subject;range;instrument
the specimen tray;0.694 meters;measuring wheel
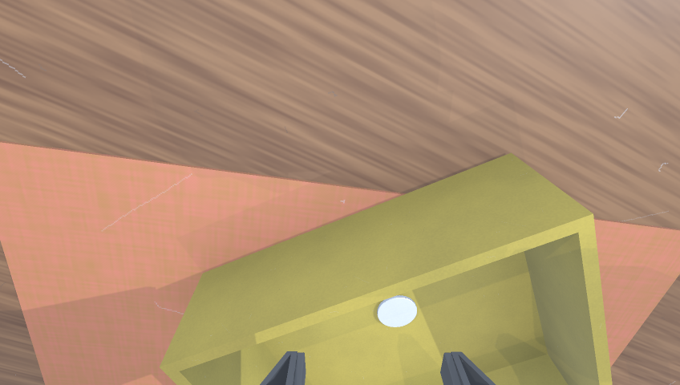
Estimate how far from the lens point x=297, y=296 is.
0.132 meters
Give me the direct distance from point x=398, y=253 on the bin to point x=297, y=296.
0.041 meters
